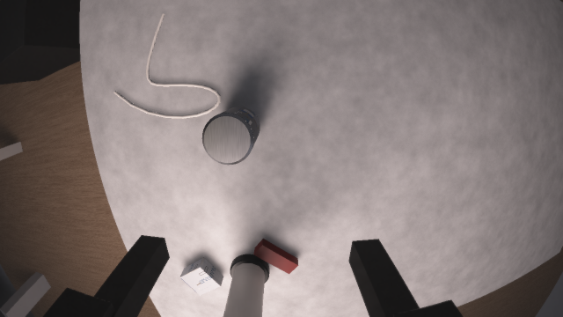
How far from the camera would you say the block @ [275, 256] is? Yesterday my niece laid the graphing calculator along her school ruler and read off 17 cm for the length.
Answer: 49.2 cm
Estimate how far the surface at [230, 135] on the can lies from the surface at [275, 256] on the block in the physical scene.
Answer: 29.1 cm
